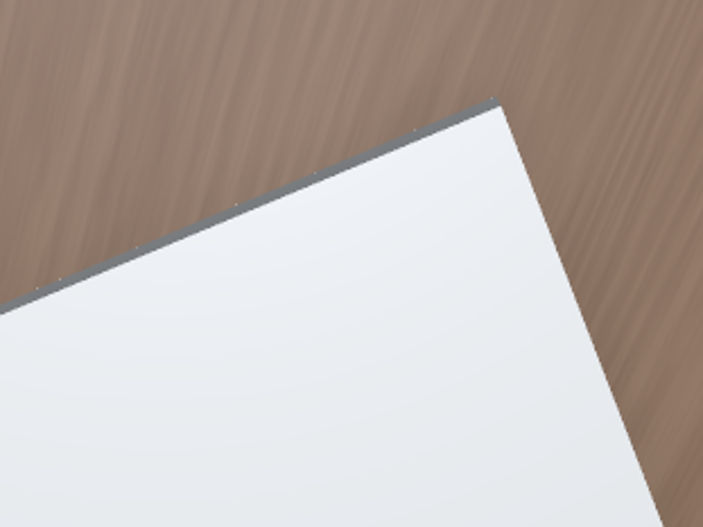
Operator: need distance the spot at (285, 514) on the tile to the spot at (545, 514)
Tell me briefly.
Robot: The distance is about 3.7 cm.
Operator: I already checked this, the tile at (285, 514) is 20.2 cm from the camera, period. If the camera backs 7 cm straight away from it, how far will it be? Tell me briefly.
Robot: That would be 27.2 cm.
